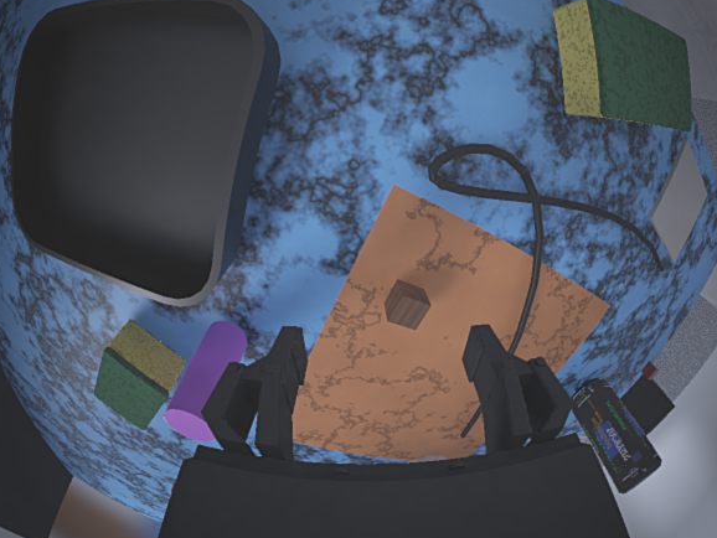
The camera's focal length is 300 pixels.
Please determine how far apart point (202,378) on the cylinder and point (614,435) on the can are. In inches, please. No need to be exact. 14 in
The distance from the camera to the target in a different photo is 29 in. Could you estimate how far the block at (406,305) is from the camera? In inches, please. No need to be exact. 6 in
